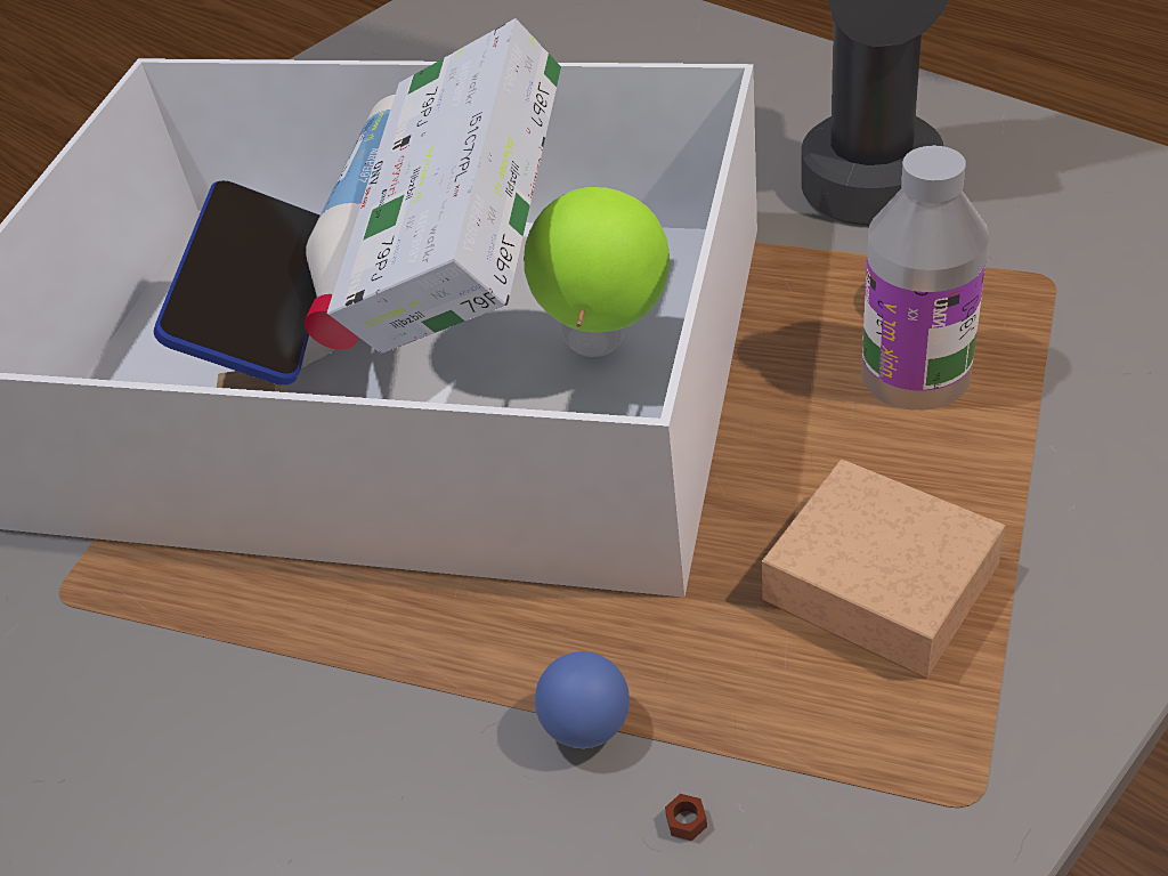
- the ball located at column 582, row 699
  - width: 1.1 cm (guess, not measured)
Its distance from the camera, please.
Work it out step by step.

Real size ≈ 4.1 cm
Edge pixels: (535, 699), (629, 699)
Apparent size = 629 − 535 = 94 px
Focal length ≈ 1330 px
Depth = focal length × real size / apparent size = 1330 × 4.1 / 94 = 58.0 cm
